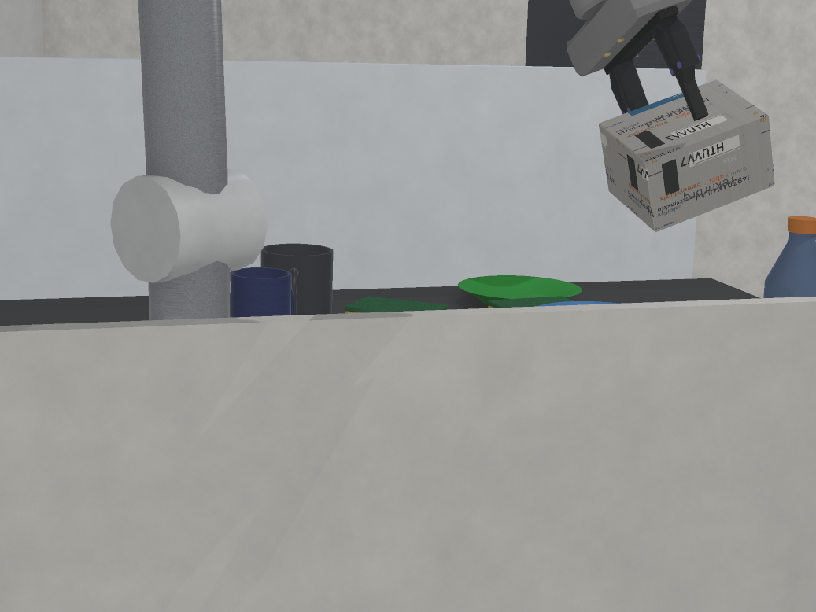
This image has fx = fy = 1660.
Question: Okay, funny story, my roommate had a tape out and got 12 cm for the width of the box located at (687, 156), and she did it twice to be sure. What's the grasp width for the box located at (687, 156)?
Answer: In reality, the box located at (687, 156) is 12 cm wide.

